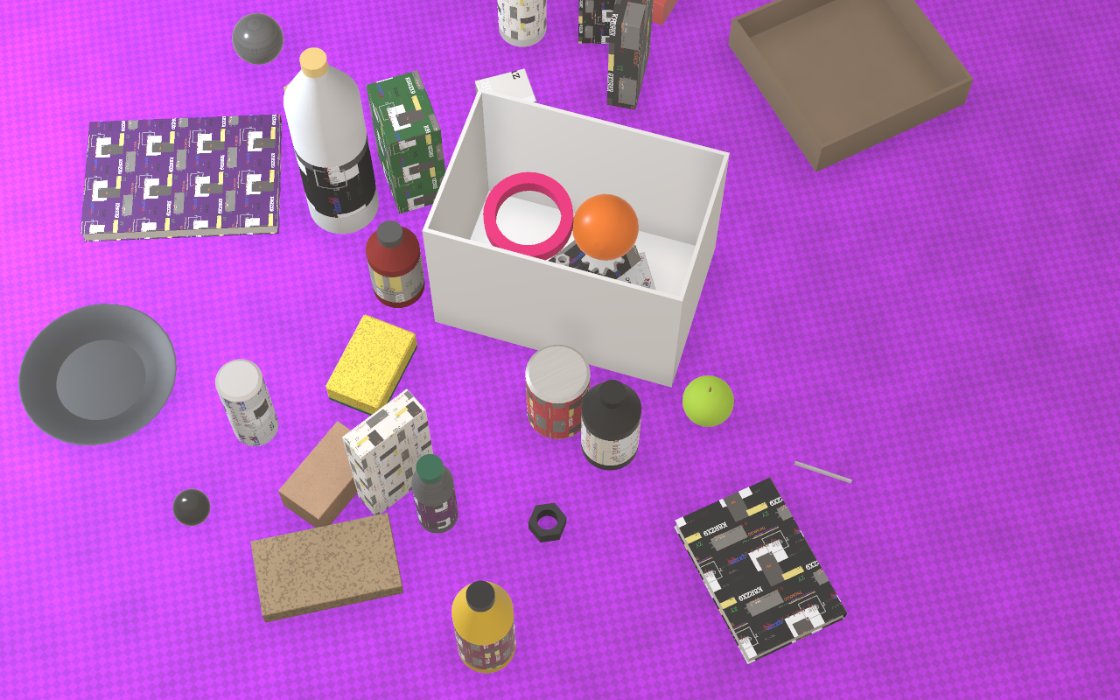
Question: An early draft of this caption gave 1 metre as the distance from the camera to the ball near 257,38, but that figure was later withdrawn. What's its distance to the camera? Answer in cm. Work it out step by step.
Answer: Real span ~ 6.5 cm
Opposite edges: (232, 38), (283, 38)
Span in pixels = 283 - 232 = 51 px
Focal length ~ 1790 px
Distance = focal length * real span / span in pixels = 1790 * 6.5 / 51 = 228.1 cm
